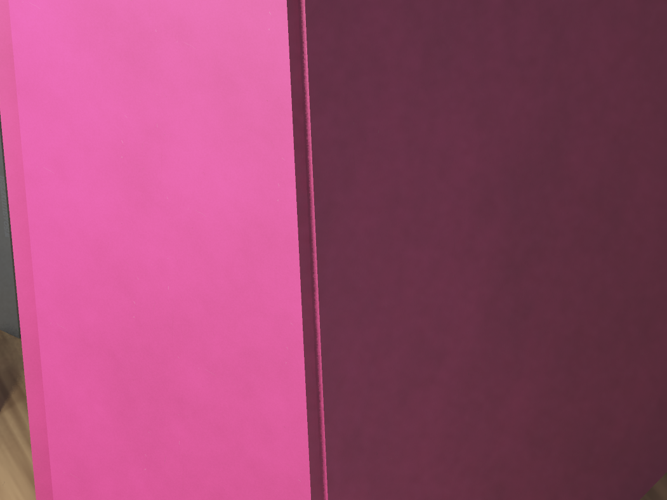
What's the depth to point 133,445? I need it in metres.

1.78

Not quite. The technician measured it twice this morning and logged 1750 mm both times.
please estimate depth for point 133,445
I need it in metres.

1.75

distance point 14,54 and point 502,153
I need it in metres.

0.25

